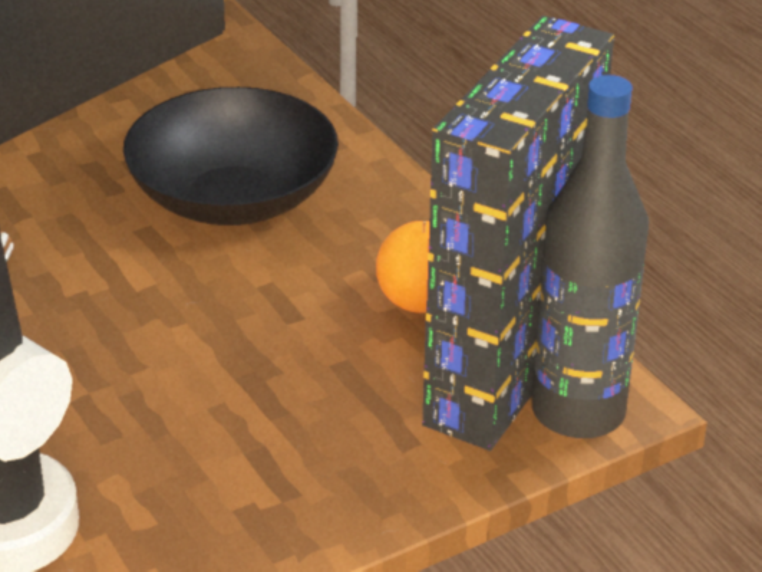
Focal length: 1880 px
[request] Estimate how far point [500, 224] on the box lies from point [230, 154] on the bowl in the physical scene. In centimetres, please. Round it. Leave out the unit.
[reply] 51
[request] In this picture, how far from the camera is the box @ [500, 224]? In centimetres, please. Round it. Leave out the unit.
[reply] 134
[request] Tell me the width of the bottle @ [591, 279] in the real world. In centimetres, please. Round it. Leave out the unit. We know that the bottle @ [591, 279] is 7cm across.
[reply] 7
